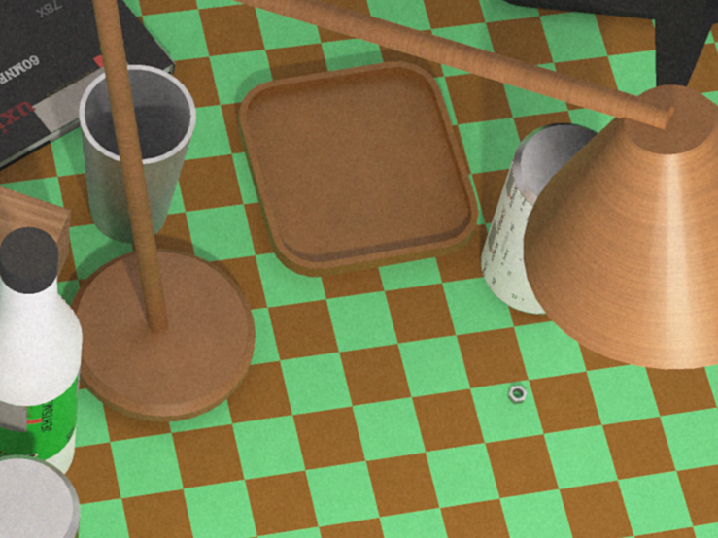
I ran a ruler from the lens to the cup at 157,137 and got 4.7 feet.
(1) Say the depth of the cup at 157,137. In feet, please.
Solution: 4.7
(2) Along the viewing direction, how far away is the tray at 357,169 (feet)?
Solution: 4.9
